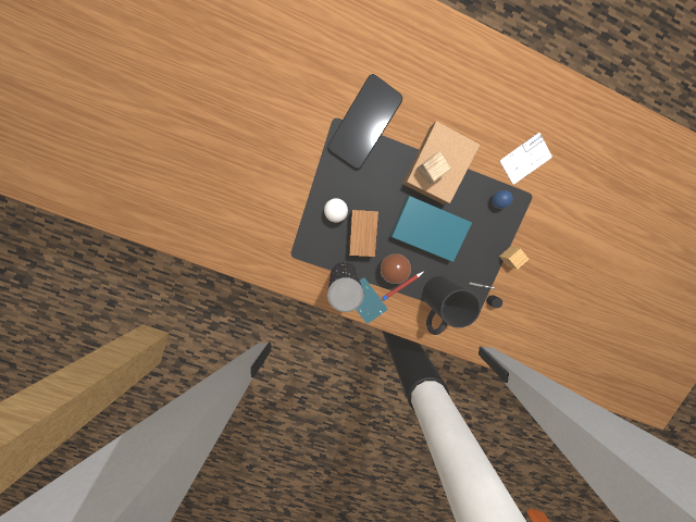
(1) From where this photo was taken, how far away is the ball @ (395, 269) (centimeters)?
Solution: 42.8 cm
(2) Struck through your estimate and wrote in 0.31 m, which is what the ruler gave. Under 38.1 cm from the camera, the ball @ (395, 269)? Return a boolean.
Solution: true
